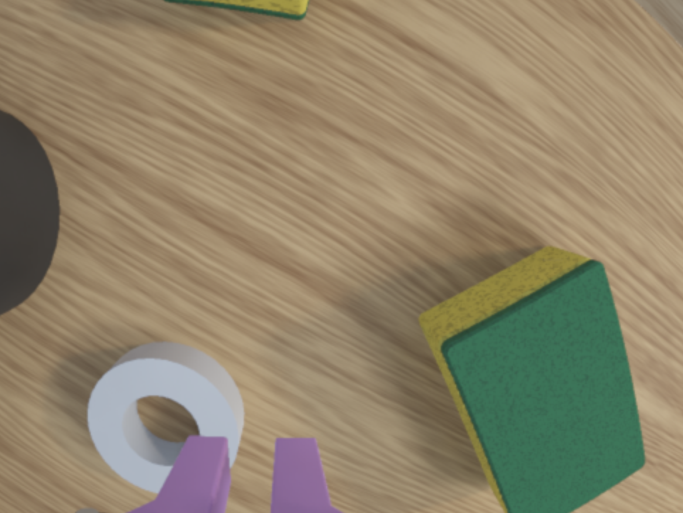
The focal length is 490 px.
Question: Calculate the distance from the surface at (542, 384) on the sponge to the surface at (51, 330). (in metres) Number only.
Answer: 0.194

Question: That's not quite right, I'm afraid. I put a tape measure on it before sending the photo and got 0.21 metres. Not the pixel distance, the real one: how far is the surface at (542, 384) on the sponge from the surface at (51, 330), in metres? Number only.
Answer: 0.21

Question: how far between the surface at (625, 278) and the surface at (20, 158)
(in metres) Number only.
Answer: 0.272

